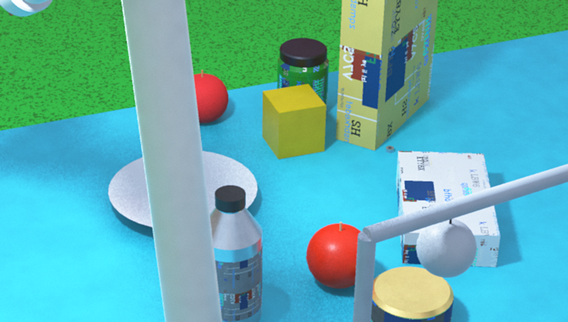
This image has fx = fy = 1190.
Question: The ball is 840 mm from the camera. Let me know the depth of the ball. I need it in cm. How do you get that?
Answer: Distance from the camera = 84.0 cm (given)
No estimate is needed, so the answer is 84.0 cm.
